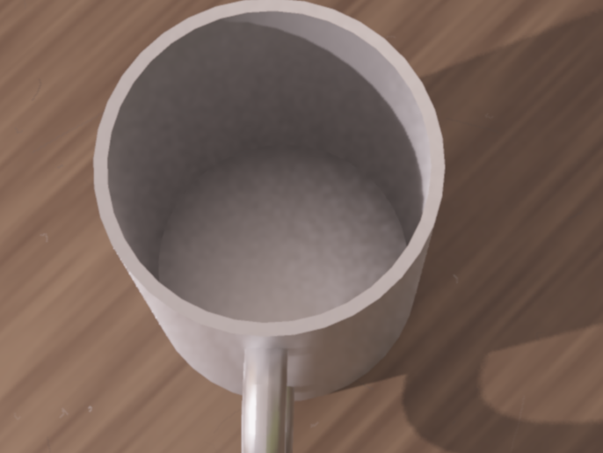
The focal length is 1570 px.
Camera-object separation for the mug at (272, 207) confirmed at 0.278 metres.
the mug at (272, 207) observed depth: 0.278 metres.
